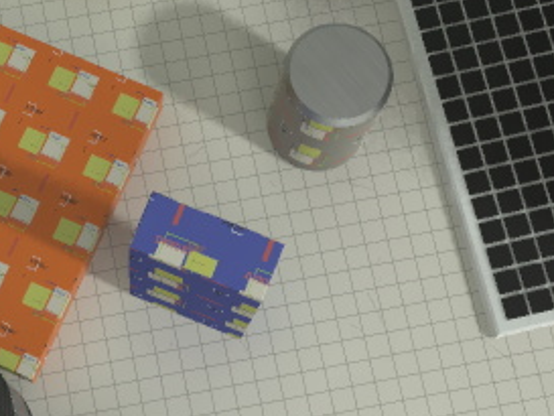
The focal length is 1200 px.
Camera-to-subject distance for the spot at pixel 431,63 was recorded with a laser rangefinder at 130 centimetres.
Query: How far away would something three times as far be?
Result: 390 centimetres
